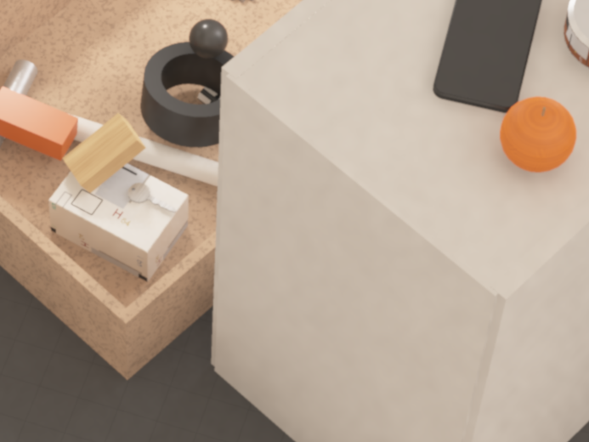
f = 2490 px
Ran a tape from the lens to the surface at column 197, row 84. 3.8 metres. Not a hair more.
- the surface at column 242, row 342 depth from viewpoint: 3.4 metres
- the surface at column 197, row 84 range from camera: 3.8 metres
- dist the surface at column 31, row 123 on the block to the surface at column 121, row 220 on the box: 0.2 metres
